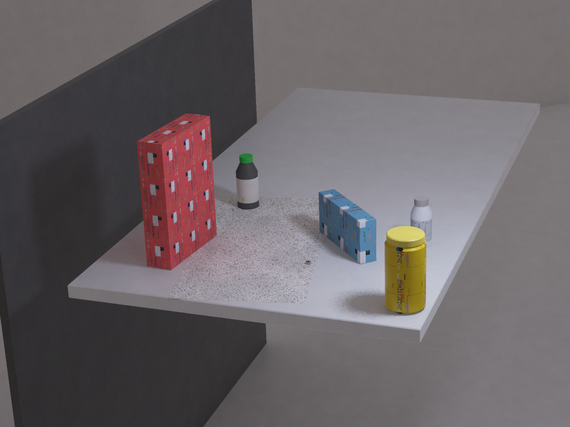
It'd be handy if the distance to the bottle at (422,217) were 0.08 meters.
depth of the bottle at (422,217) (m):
2.54
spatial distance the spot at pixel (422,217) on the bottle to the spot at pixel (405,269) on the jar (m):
0.31
